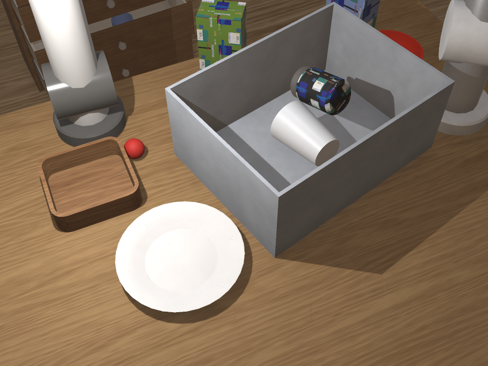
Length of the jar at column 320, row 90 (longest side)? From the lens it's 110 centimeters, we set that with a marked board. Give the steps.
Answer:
Distance from the camera ≈ 110.0 cm (your figure)
Endpoints: (292, 79), (348, 101)
Size in the image = √((348 − 292)² + (101 − 79)²) = 60 px
Focal length ≈ 590 px
True size = distance from the camera × size in the image ÷ focal length = 110.0 × 60 ÷ 590 = 11.2 cm
